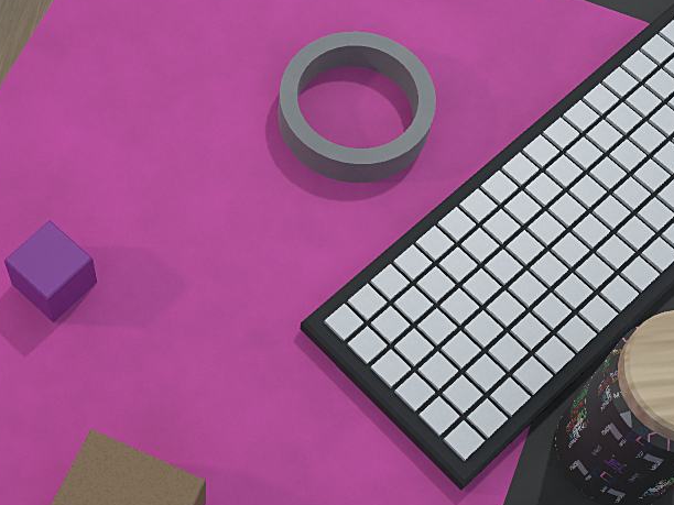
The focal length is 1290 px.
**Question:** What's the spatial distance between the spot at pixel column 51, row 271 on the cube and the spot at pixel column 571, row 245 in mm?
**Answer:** 307

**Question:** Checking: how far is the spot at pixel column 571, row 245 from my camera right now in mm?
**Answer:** 781

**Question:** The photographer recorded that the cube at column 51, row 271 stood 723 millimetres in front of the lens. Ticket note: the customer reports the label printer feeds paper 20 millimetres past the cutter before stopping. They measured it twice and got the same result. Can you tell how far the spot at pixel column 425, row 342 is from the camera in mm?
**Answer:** 746

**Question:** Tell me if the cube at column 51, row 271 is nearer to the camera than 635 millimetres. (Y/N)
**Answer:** N

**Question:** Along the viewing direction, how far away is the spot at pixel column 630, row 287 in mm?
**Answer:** 773

